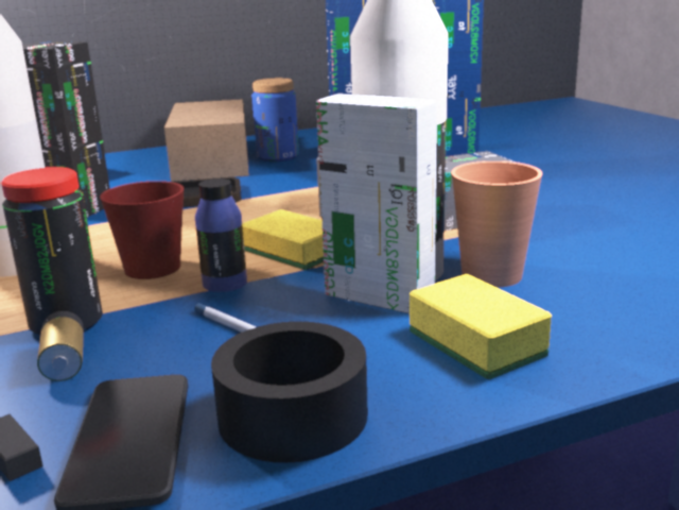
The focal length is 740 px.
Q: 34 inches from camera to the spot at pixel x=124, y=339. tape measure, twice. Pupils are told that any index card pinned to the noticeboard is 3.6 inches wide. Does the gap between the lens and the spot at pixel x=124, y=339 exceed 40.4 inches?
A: No.
